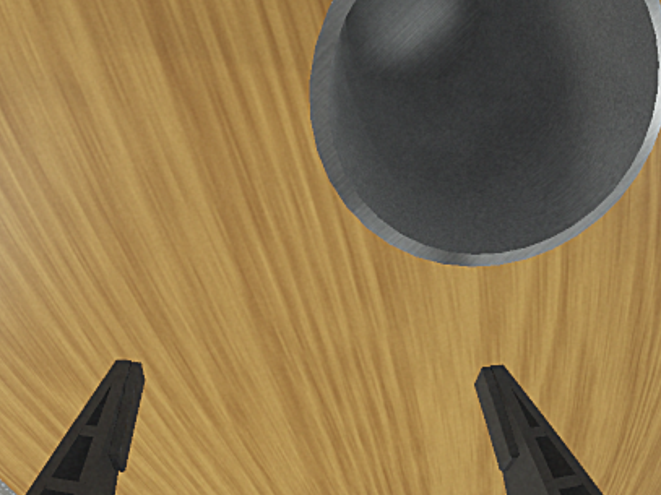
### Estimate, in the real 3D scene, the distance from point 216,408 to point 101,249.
0.104 metres

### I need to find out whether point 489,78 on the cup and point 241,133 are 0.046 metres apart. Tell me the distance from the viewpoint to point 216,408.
0.254 metres

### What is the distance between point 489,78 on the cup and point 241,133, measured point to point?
0.083 metres

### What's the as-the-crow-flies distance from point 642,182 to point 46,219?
0.244 metres

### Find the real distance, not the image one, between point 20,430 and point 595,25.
0.337 metres

